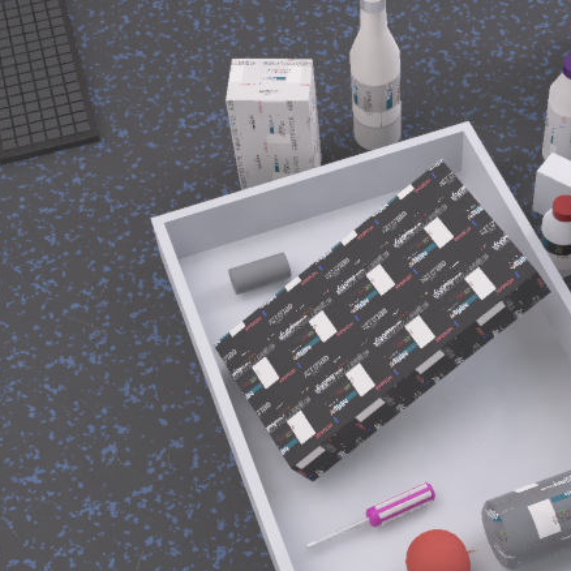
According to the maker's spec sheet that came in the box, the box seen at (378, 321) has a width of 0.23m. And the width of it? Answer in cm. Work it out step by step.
True size = 23.0 cm, as given
There's nothing to calculate: the width is 23.0 cm.
